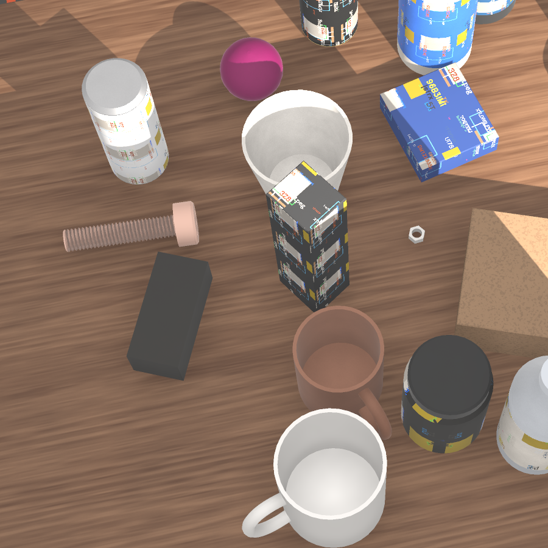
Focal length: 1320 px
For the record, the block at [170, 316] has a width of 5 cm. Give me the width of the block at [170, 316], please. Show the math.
Physical span = 5.0 cm (from the question)
Answer: 5.0 cm
